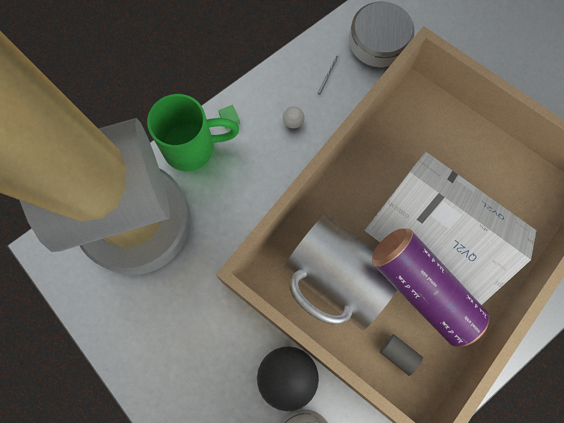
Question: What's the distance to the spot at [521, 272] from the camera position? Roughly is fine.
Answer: 26 inches

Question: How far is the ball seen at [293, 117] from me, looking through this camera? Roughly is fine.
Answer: 27 inches

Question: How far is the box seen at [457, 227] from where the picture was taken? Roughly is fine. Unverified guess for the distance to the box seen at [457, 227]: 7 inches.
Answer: 22 inches

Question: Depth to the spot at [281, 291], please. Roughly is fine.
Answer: 25 inches

